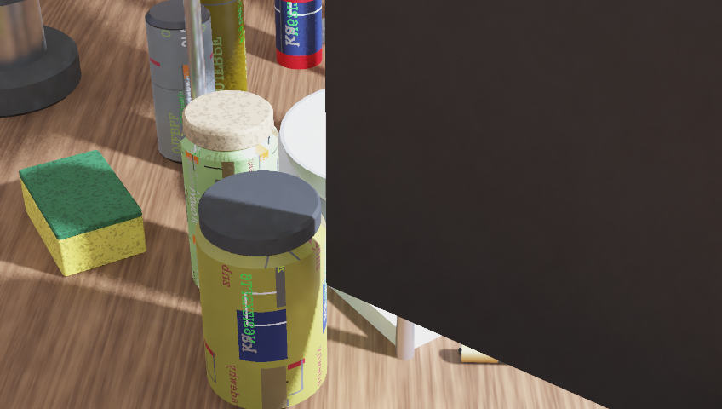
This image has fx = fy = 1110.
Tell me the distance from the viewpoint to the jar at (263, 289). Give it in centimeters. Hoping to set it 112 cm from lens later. about 66 cm
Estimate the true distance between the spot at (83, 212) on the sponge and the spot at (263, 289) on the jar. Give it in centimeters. about 24 cm
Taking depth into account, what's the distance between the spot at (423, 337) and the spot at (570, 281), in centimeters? about 22 cm
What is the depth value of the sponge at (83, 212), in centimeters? about 83 cm
